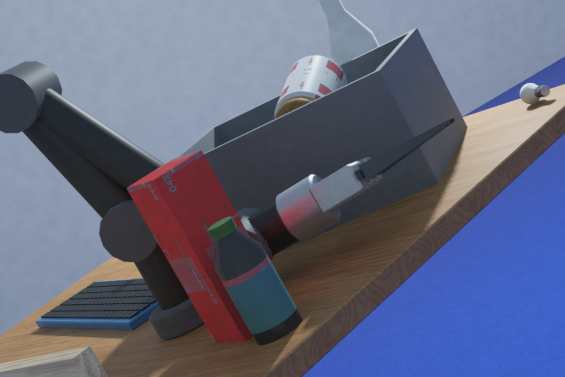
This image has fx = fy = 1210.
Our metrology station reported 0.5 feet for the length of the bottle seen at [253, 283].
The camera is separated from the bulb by 6.1 feet.
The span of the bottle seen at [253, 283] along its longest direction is 0.5 feet.
